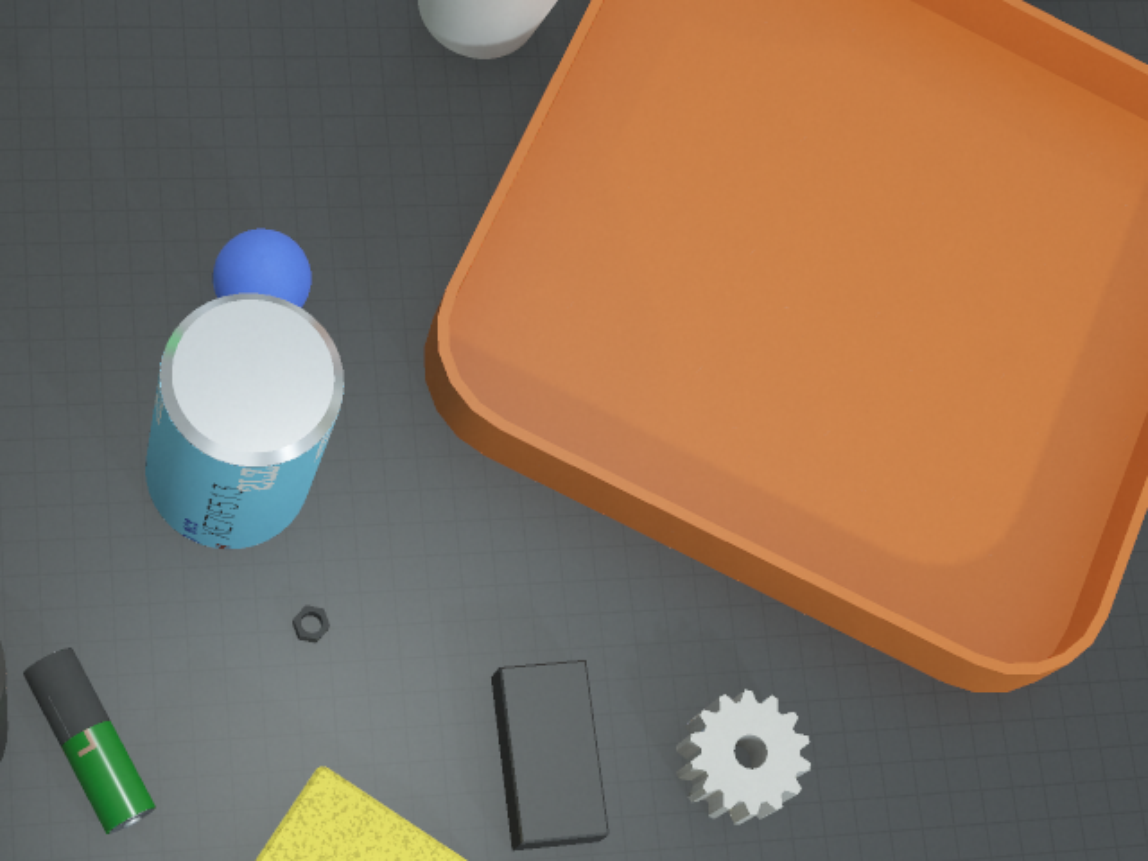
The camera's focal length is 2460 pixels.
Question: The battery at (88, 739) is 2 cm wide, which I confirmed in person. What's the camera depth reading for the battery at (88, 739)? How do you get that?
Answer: True span ≈ 2.0 cm (given)
Endpoints: (66, 753), (113, 728)
Apparent span = √((113 - 66)² + (753 - 728)²) = 53 px
Depth = focal length · true span / apparent span = 2460 · 2.0 / 53 = 92.8 cm
